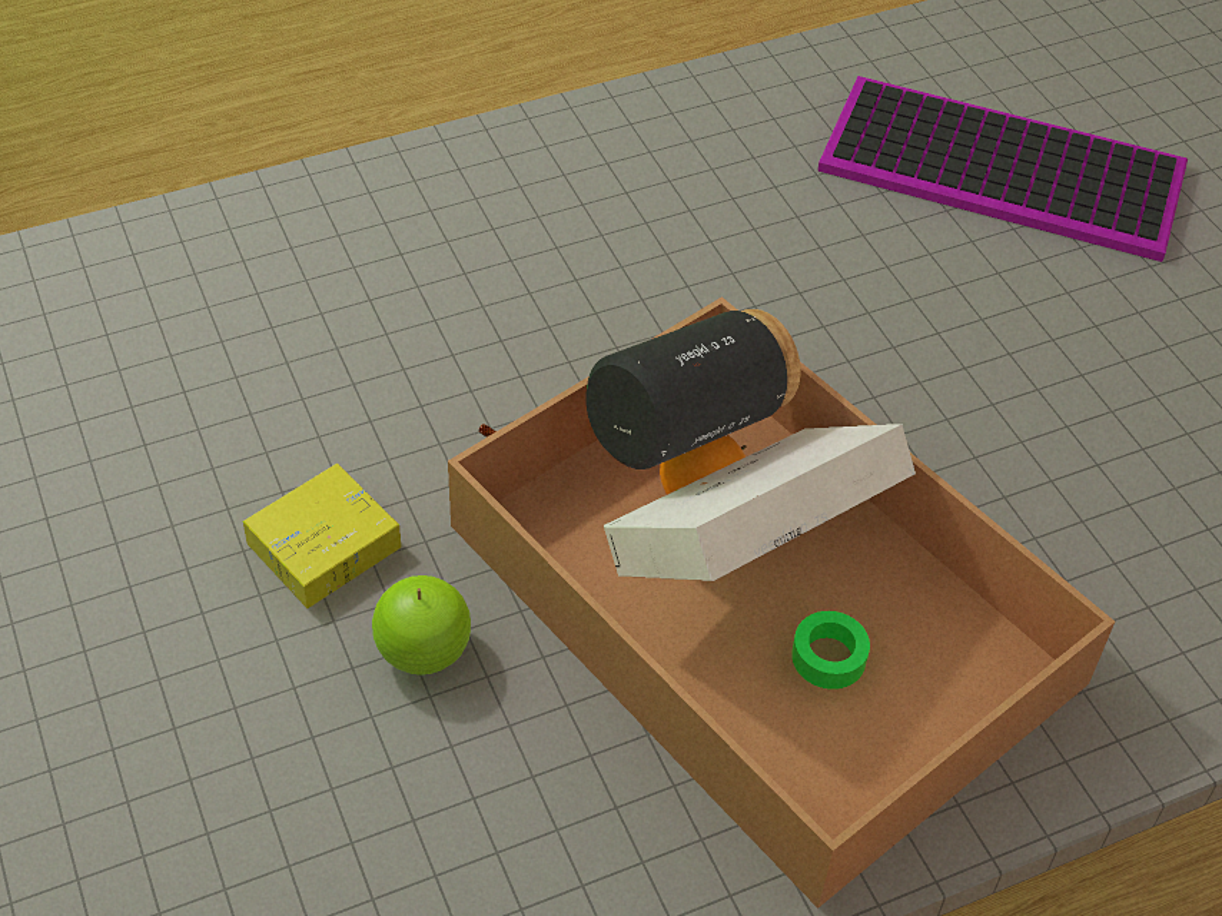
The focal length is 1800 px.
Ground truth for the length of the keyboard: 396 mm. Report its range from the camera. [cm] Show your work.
Real span ~ 39.6 cm (as stated)
Edge pixels: (835, 125), (1175, 210)
Span in the image = sqrt((1175 - 835)**2 + (210 - 125)**2) = 350 px
Depth = focal length * real span / span in the image = 1800 * 39.6 / 350 = 203.7 cm
